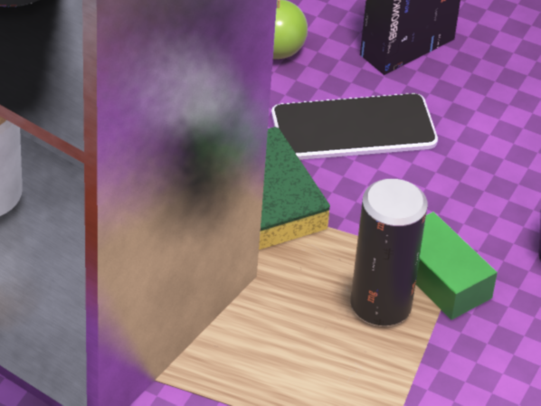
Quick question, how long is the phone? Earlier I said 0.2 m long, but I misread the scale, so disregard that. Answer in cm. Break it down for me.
Depth ≈ 191.7 cm
Edge pixels: (282, 132), (431, 120)
Size in the image = √((431 - 282)² + (132 - 120)²) = 149 px
Focal length ≈ 2030 px
Actual size = depth × size in the image / focal length = 191.7 × 149 / 2030 = 14.1 cm
